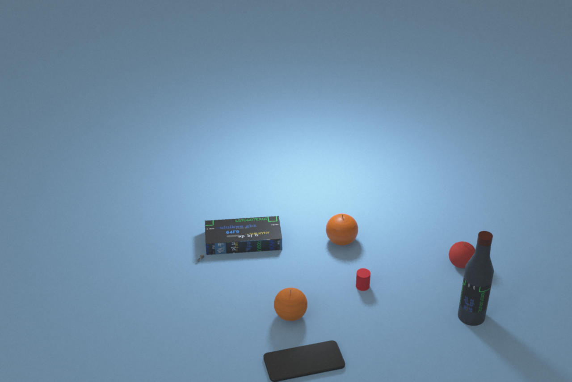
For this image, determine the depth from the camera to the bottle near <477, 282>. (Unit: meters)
Approximately 1.77 m.
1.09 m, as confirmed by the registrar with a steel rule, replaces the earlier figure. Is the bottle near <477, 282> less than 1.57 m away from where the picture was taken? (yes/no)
Yes.
